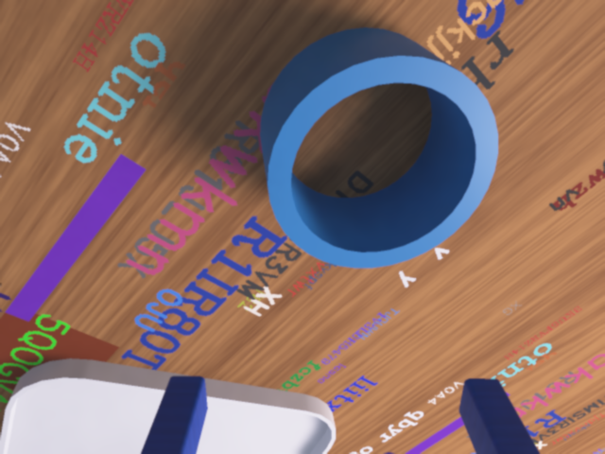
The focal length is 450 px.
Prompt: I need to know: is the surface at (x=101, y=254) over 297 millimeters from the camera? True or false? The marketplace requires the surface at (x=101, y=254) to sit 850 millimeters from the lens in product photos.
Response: False

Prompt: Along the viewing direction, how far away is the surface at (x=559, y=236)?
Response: The depth is 280 millimeters.

